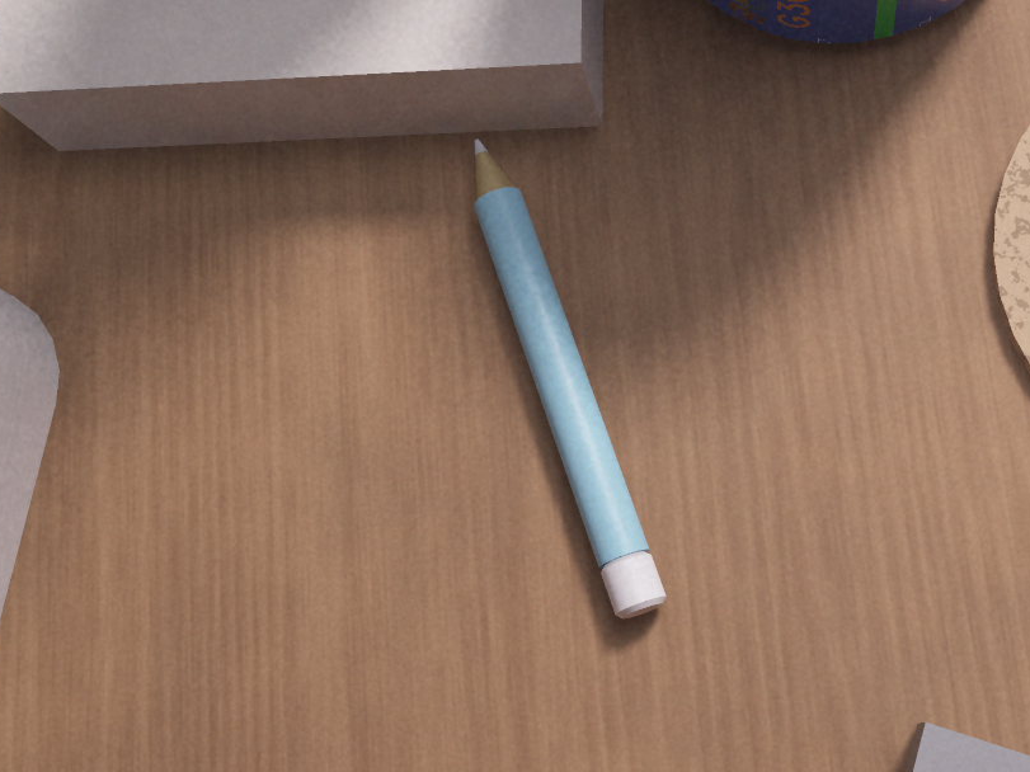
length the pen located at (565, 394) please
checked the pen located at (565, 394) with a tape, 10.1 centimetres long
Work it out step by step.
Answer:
Real span = 10.1 cm (from the question)
Answer: 10.1 cm
